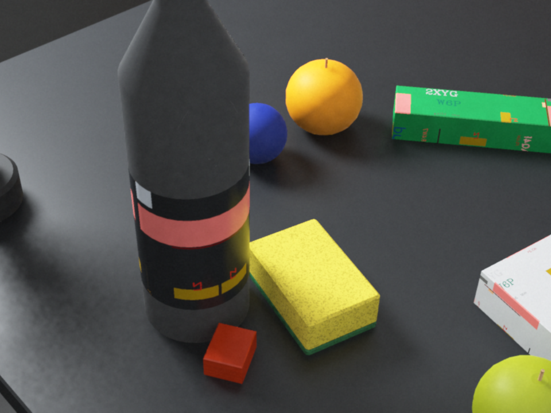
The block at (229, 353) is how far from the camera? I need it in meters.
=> 0.706
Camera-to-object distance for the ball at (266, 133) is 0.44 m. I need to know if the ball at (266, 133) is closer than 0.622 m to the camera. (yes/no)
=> yes
